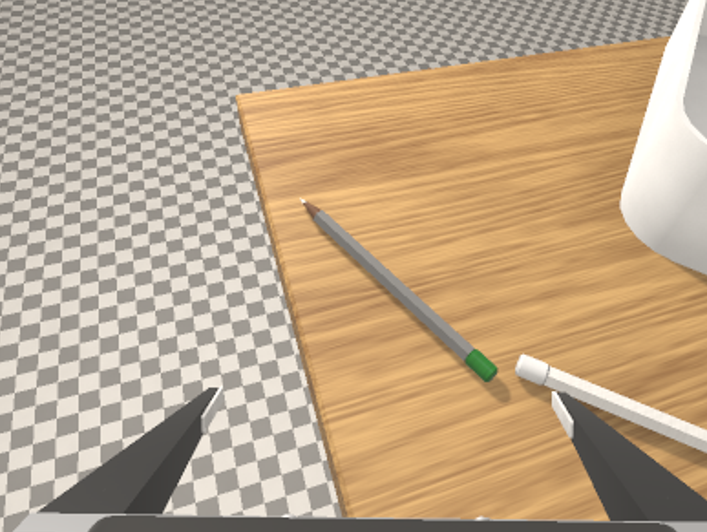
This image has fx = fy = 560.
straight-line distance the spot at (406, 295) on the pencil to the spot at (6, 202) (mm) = 1566
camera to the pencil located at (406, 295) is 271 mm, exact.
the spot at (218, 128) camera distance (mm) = 1776
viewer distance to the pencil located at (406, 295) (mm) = 271
